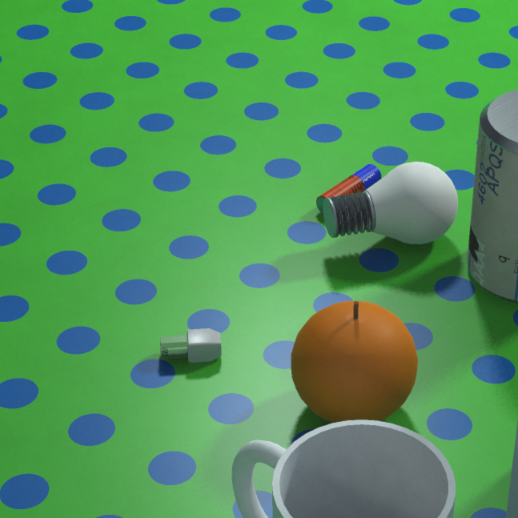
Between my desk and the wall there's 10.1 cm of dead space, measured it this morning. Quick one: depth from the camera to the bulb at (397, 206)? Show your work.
Physical size ≈ 4.0 cm
Edge pixels: (390, 171), (390, 237)
Size in pixels = 237 - 171 = 66 px
Focal length ≈ 1470 px
Depth = focal length × physical size / size in pixels = 1470 × 4.0 / 66 = 89.1 cm
